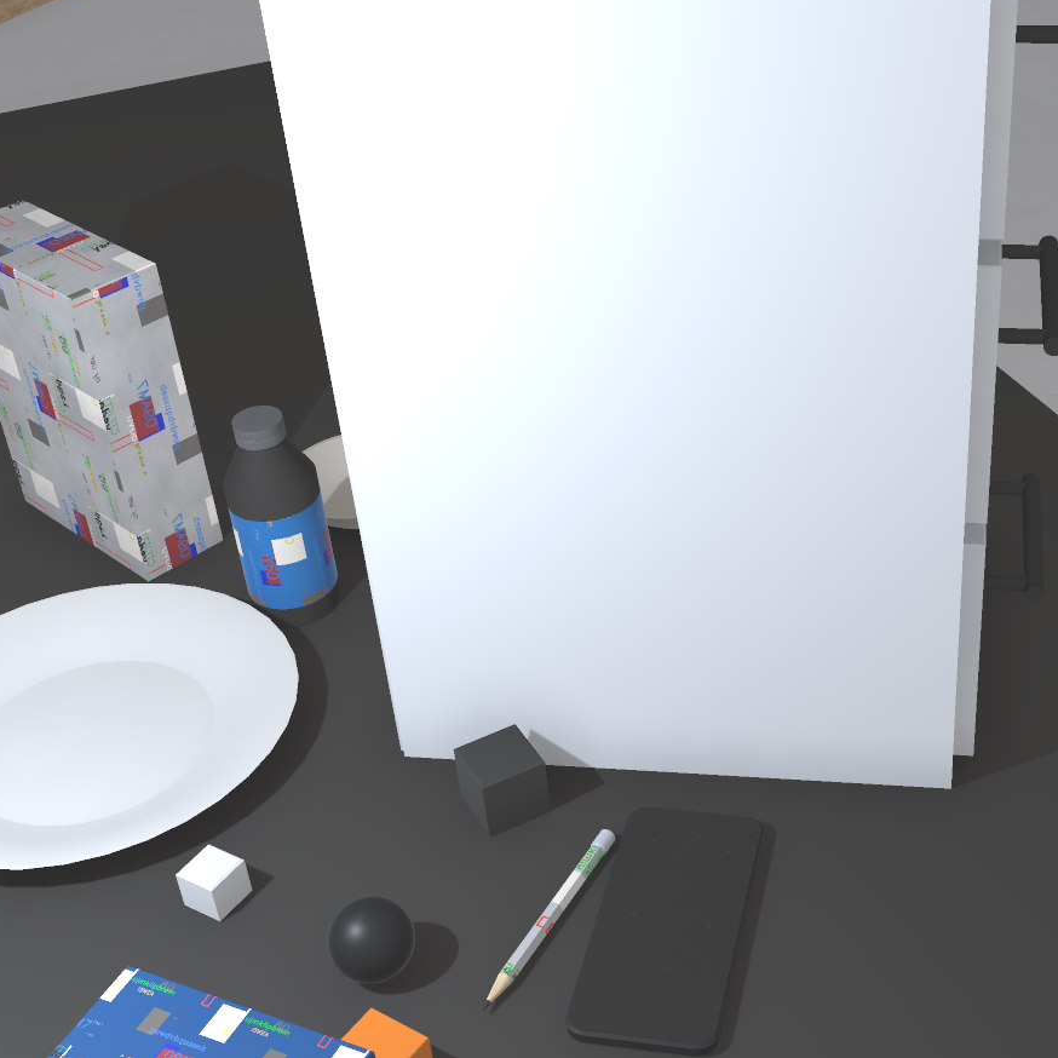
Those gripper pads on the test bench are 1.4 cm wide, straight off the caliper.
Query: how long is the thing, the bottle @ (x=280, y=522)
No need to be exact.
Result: 14 cm
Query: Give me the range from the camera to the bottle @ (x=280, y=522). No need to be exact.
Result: 108 cm
